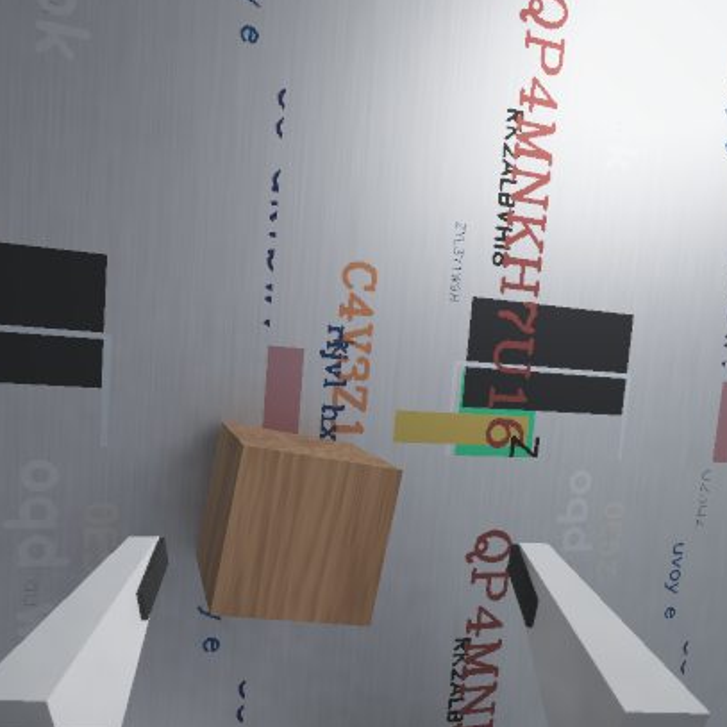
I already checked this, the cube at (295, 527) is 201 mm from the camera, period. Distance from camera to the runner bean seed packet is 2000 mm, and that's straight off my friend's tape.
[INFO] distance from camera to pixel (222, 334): 246 mm
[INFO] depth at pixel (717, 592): 344 mm
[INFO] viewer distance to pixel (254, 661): 256 mm
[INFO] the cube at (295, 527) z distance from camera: 201 mm
